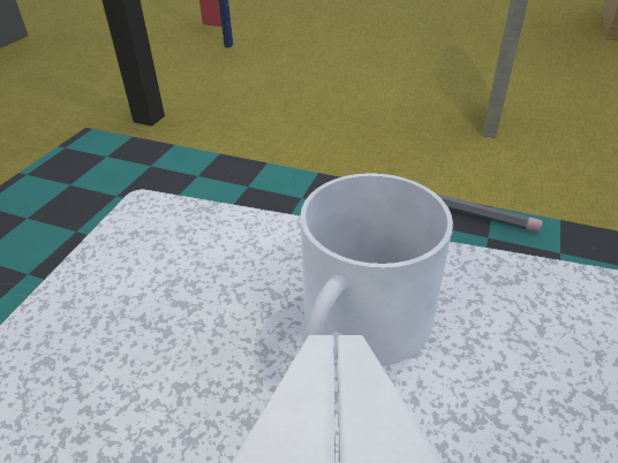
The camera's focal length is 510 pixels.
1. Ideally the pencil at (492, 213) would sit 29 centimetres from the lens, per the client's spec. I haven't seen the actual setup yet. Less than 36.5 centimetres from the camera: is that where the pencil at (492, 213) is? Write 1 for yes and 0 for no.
0
